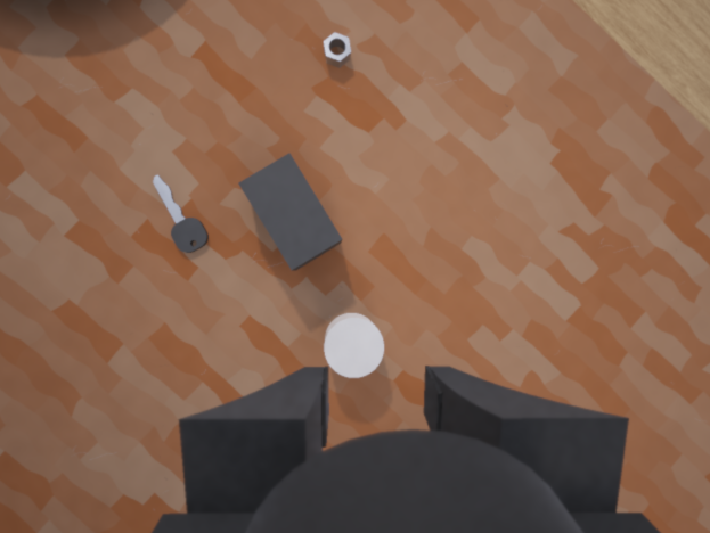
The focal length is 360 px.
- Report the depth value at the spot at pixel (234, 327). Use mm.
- 231 millimeters
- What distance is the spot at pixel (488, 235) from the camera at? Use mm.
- 244 millimeters
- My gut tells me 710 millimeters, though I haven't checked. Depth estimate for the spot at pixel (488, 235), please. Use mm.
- 244 millimeters
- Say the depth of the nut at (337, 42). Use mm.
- 234 millimeters
